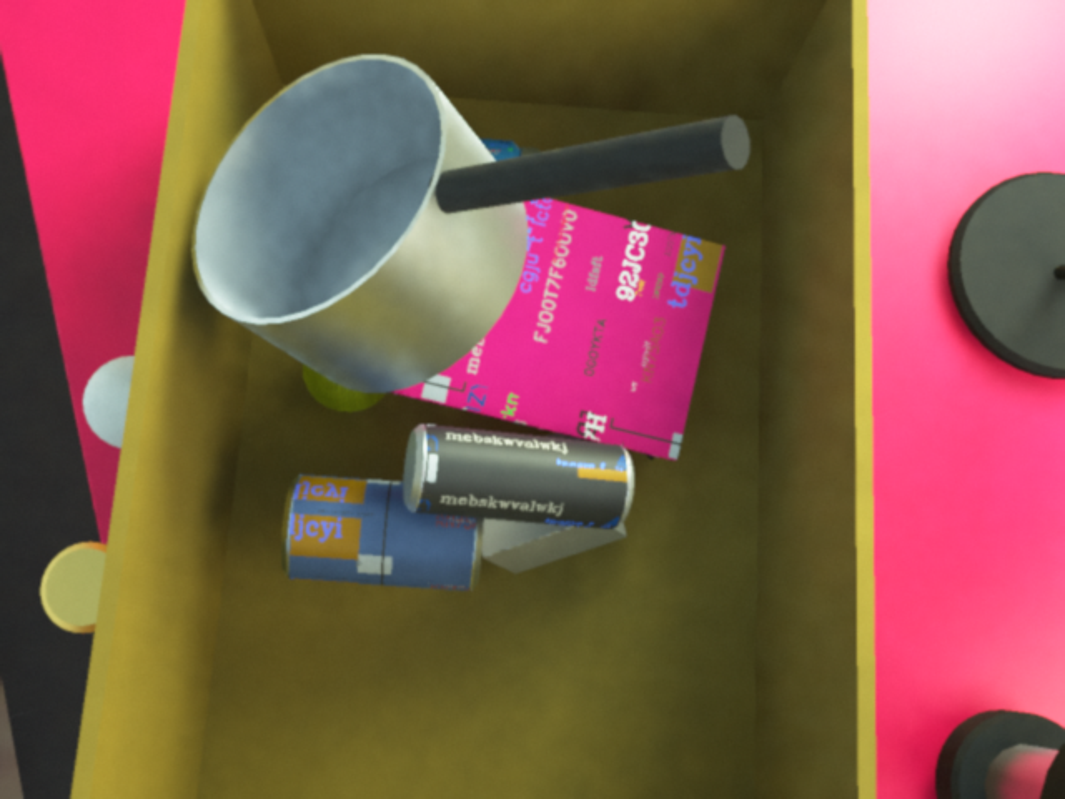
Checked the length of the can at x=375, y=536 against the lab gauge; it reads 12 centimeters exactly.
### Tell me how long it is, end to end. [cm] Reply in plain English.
That's given as 12 centimeters.

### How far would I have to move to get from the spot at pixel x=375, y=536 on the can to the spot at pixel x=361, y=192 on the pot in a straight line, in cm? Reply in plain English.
22.4 centimeters

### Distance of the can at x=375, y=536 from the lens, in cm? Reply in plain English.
Depth: 66.3 centimeters.

